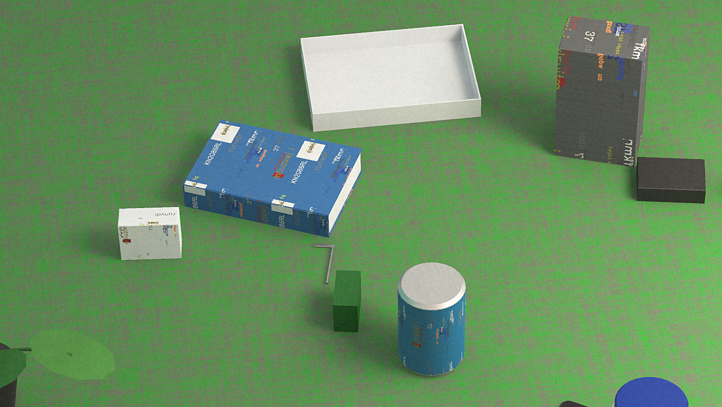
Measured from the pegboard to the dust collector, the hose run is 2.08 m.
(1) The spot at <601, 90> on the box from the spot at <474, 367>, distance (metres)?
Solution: ~0.39 m
